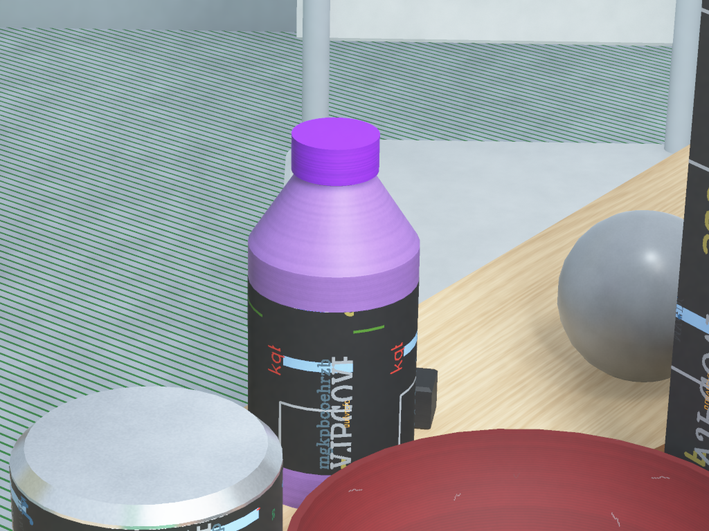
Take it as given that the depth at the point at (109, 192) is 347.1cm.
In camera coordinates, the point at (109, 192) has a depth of 347.1cm.
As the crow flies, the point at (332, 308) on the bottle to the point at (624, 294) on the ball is 14cm.
